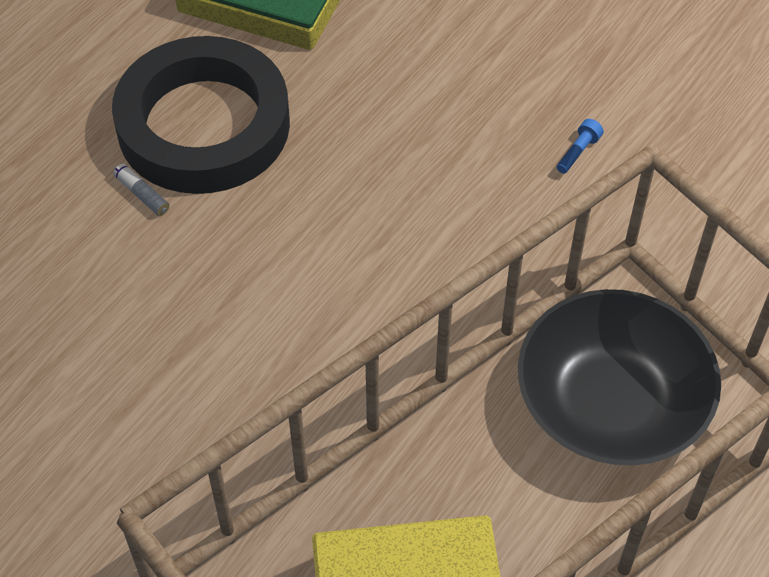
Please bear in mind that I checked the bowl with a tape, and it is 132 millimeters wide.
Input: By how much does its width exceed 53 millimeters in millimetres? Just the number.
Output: 79
